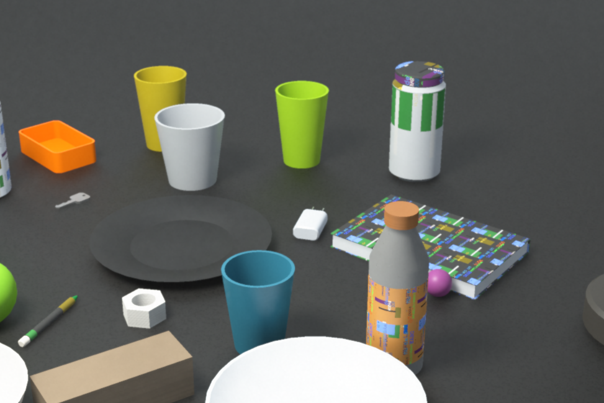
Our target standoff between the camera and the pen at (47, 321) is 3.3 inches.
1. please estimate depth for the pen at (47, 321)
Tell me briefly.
About 39.5 inches.
